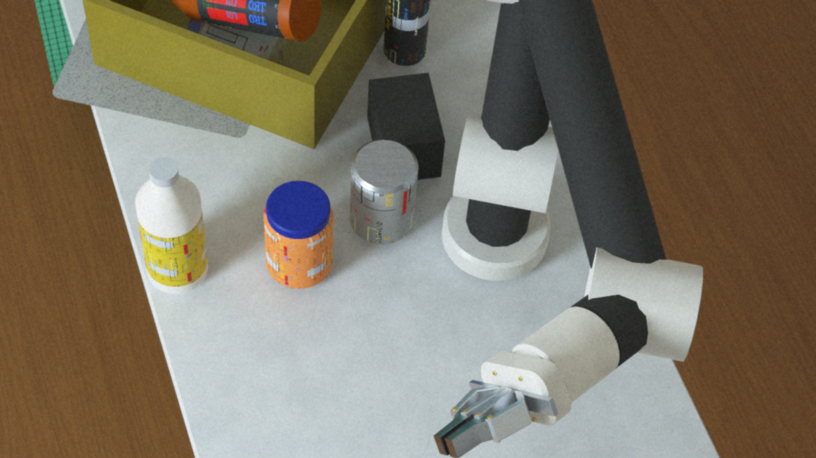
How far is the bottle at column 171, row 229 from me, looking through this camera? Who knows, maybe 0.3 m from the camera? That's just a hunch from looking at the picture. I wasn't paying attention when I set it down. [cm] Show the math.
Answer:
Real size ≈ 6.7 cm
Opposite edges: (139, 229), (202, 221)
Apparent size = √((202 − 139)² + (229 − 221)²) = 64 px
Focal length ≈ 1610 px
Depth = focal length × real size ÷ apparent size = 1610 × 6.7 ÷ 64 = 168.5 cm
